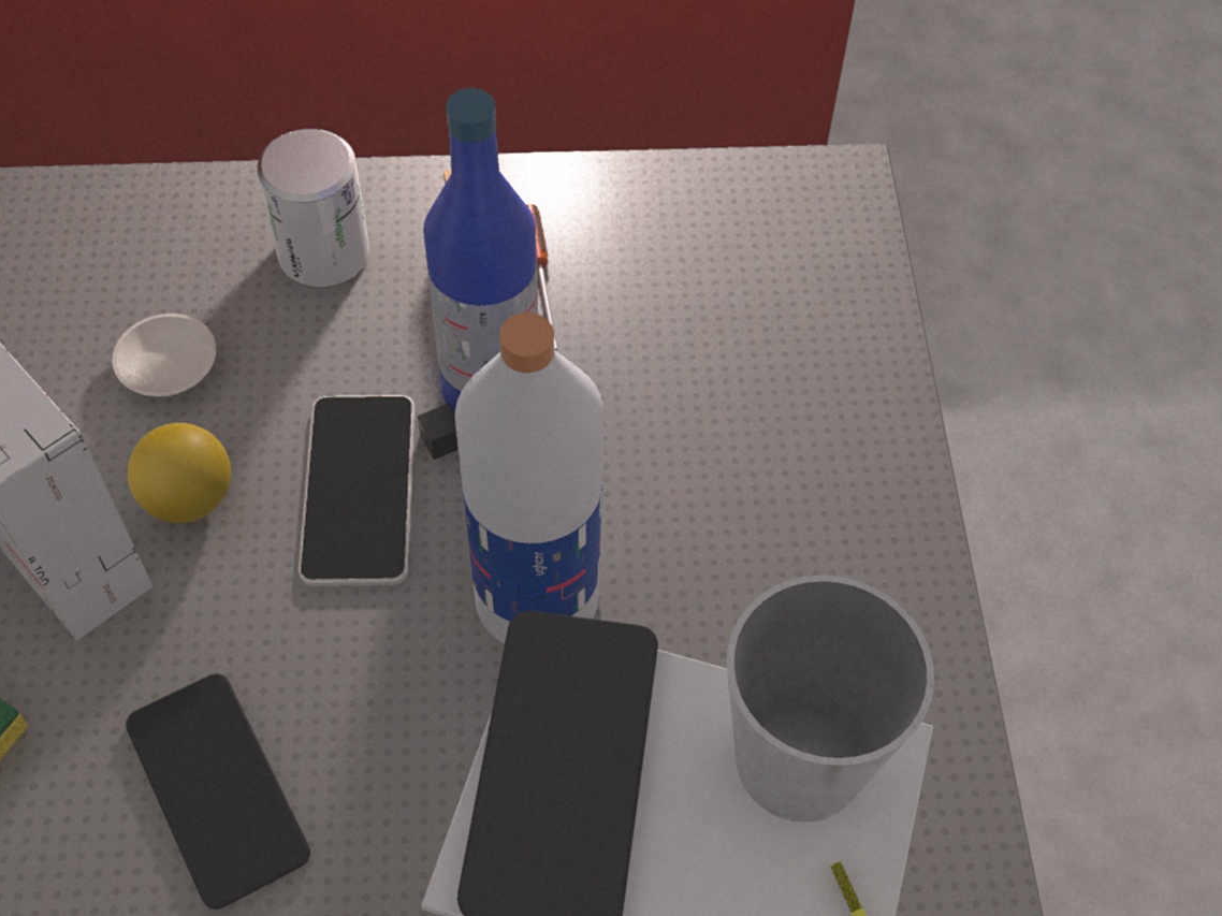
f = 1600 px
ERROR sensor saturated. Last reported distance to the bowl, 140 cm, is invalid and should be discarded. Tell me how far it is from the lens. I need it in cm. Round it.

Roughly 124 cm.

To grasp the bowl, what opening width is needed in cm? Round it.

Roughly 8 cm.

